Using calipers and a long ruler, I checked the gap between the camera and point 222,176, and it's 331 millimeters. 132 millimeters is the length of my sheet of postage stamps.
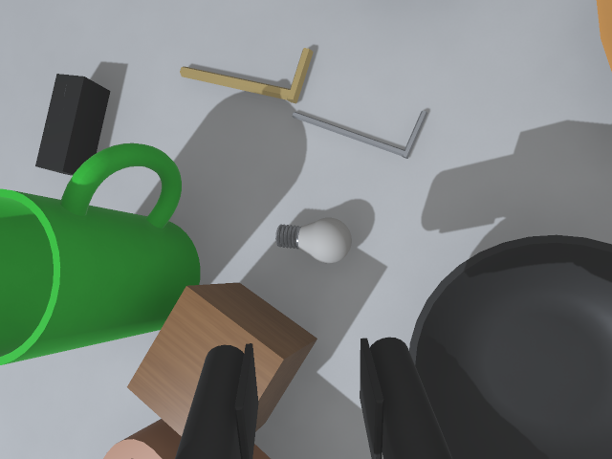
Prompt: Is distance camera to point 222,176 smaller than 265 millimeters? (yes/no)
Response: No

